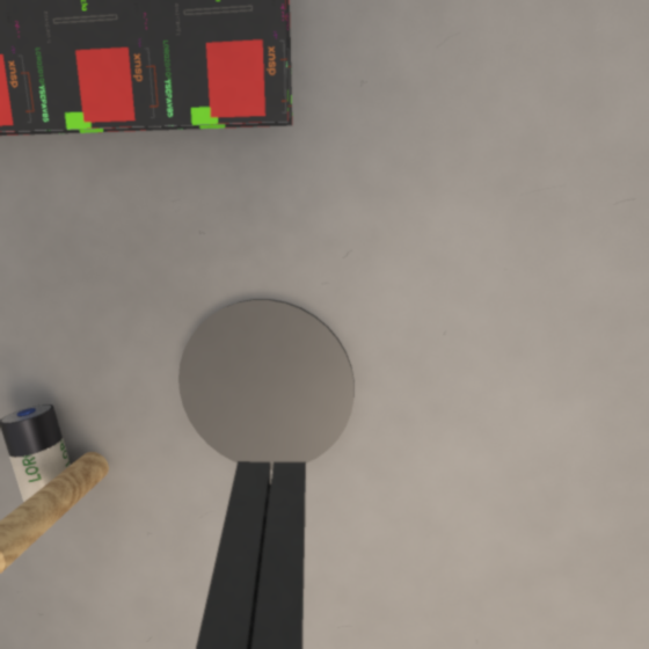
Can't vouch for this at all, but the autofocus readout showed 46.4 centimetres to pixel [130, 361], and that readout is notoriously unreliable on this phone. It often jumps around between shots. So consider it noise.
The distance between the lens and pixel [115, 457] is 26.9 centimetres.
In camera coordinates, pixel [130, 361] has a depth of 25.4 centimetres.
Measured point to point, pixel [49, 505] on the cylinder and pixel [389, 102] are 24.7 centimetres apart.
